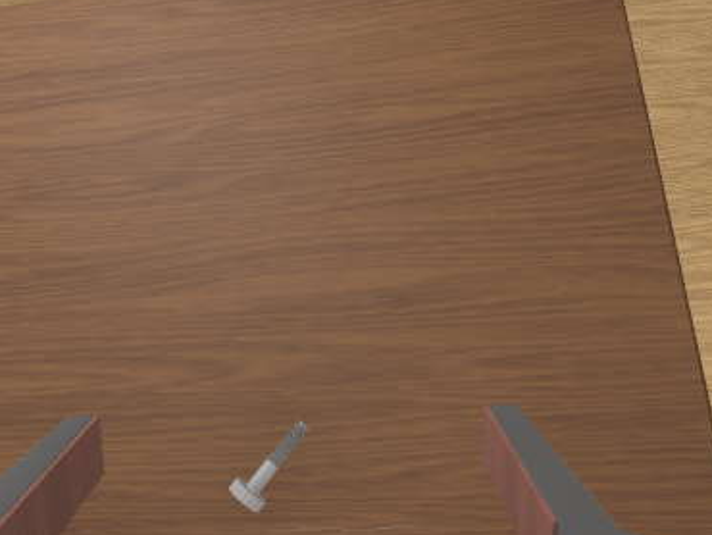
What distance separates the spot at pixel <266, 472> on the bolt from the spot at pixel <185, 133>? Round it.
~17 cm
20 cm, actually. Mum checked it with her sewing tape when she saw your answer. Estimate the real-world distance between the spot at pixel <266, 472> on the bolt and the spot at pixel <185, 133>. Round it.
20 cm
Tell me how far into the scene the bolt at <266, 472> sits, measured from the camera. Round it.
~30 cm
